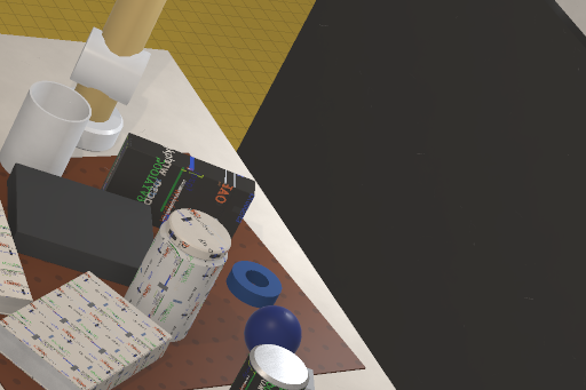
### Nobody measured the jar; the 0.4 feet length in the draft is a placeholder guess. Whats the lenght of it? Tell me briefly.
Probably 0.5 feet.

